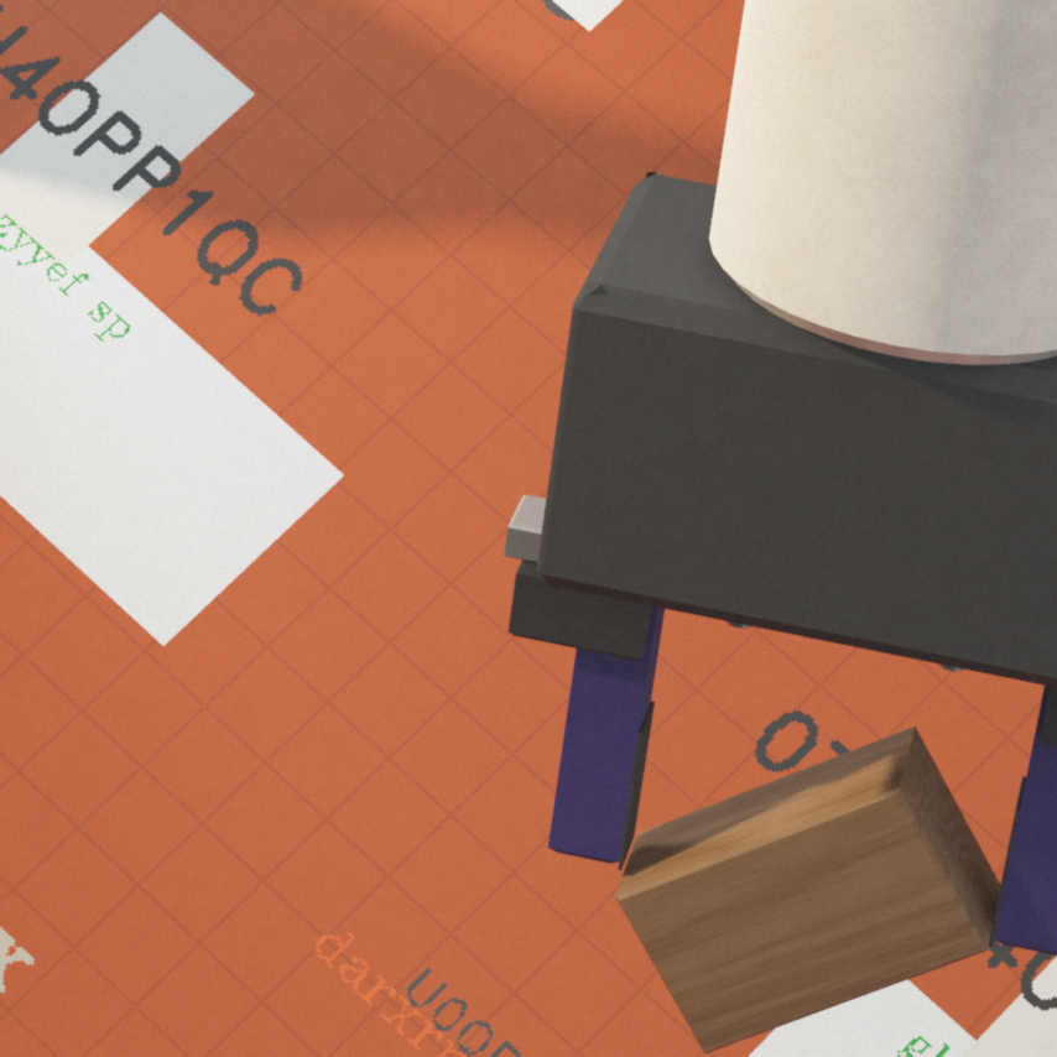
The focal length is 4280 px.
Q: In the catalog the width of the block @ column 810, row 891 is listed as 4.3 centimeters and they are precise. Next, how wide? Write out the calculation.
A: Actual size: about 4.3 cm, as given
No estimate is needed, so the answer is 4.3 cm.
